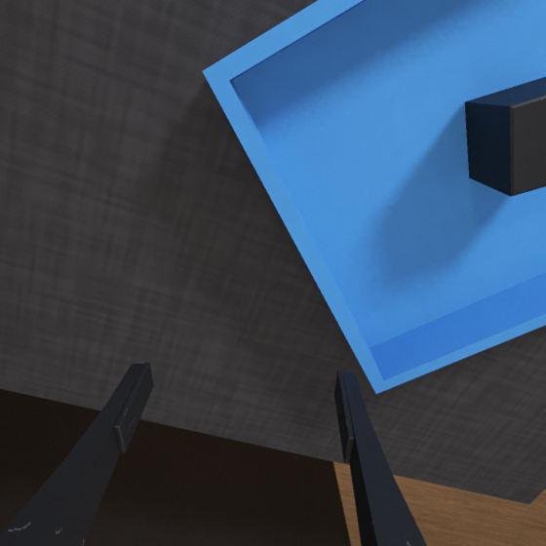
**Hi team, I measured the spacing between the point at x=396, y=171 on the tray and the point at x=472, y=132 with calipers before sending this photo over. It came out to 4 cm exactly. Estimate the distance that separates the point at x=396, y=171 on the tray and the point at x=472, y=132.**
4 cm

